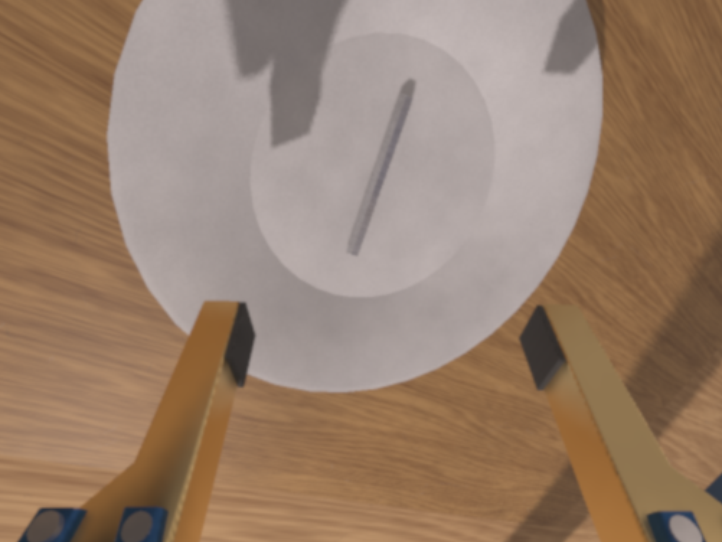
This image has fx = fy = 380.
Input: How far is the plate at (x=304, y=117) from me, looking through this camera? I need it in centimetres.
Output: I'd estimate 13 centimetres.
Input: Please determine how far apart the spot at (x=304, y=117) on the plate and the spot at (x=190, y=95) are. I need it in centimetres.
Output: It comes to 3.7 centimetres.
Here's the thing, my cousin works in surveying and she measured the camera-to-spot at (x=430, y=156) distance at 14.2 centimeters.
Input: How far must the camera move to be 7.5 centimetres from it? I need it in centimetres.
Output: That would be 6.7 centimetres.
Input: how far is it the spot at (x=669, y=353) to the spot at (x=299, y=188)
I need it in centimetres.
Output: 29.3 centimetres
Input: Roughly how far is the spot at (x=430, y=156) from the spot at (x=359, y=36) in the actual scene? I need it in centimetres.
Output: 4.7 centimetres
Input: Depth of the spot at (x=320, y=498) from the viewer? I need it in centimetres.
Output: It's 21.3 centimetres away.
